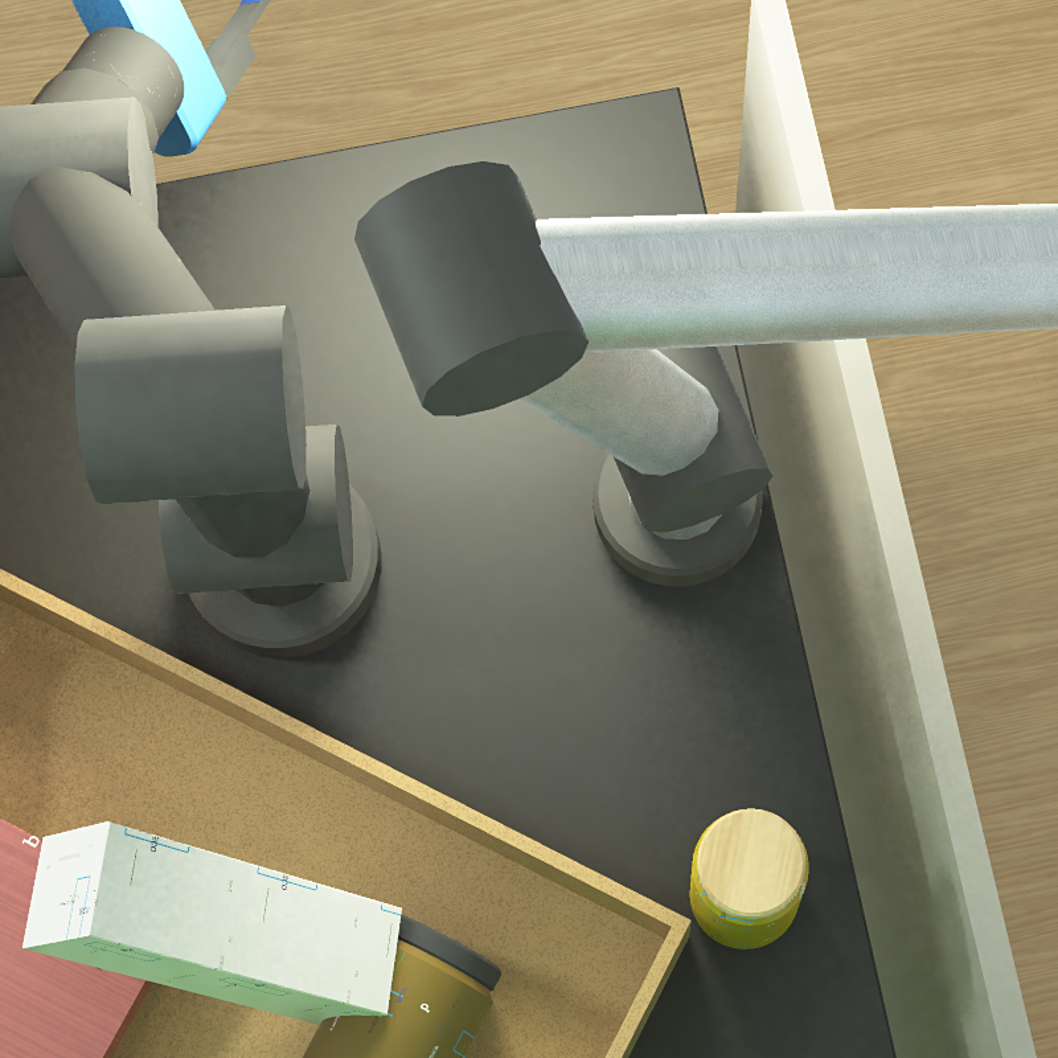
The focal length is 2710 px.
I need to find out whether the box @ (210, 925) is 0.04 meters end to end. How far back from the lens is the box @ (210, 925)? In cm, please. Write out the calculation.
Real span ≈ 22.2 cm
Edge pixels: (36, 877), (393, 969)
Apparent span = √((393 − 36)² + (969 − 877)²) = 369 px
Depth = focal length × real span / apparent span = 2710 × 22.2 / 369 = 163.0 cm
